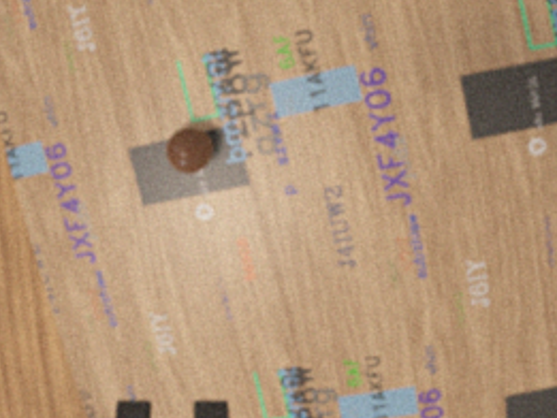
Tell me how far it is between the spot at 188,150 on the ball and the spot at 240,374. ~15.2 centimeters
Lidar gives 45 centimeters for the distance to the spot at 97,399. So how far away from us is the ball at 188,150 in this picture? ~37.3 centimeters
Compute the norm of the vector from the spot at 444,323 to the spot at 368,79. ~15.1 centimeters
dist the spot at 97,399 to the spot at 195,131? ~20.6 centimeters
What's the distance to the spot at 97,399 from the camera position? 45 centimeters
